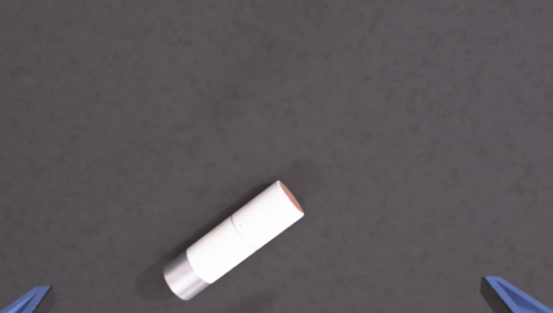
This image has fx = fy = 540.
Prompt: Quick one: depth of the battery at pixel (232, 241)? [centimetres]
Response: 17.3 centimetres

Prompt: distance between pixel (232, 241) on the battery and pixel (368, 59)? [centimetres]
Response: 7.4 centimetres

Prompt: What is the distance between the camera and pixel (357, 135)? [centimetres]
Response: 18.1 centimetres

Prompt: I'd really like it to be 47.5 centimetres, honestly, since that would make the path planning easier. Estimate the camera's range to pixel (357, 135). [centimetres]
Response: 18.1 centimetres

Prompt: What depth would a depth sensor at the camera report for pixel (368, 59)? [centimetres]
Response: 17.5 centimetres

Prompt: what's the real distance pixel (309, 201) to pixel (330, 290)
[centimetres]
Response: 3.6 centimetres

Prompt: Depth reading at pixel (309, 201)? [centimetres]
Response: 18.6 centimetres

